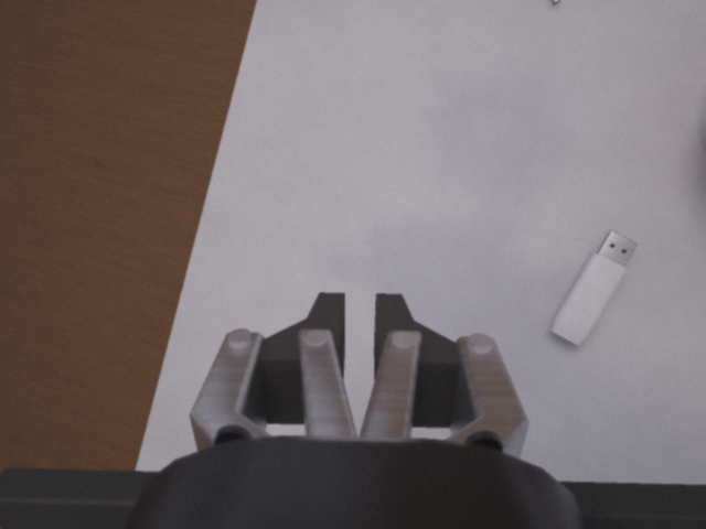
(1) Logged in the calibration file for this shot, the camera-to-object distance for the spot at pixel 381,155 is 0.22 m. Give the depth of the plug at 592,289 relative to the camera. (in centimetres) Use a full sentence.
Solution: Along the camera's viewing axis, the plug at 592,289 is 19 cm out.
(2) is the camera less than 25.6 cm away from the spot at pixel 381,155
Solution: Yes
